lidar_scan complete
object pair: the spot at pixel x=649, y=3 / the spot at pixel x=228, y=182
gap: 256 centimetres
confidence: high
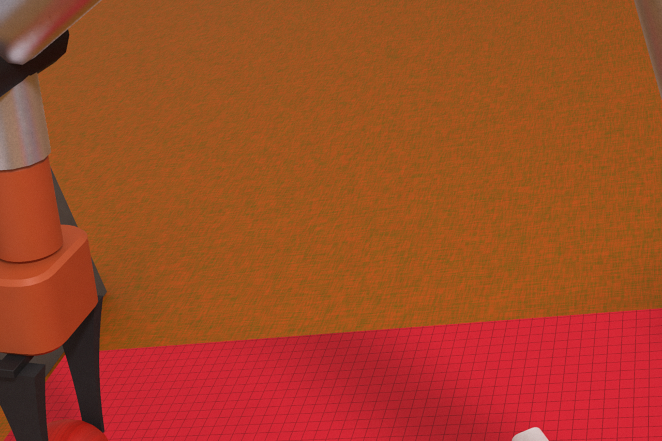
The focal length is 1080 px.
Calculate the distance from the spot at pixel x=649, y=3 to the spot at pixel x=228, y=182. 256 centimetres
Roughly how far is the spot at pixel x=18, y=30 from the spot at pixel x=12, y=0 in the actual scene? Approx. 2 centimetres
